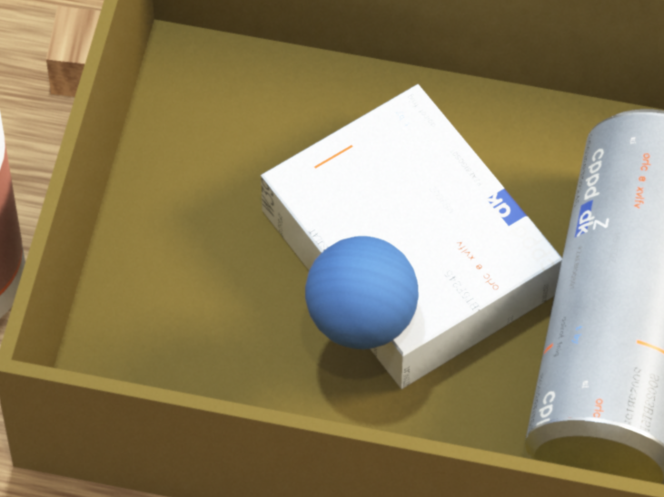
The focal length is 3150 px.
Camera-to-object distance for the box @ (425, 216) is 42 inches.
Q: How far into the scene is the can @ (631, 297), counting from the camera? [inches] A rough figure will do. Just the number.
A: 40
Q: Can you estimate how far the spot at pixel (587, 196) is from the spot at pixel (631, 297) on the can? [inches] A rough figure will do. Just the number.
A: 2
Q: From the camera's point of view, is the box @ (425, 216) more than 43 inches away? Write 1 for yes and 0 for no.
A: 0
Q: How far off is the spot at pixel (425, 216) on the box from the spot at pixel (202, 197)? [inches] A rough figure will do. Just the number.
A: 3
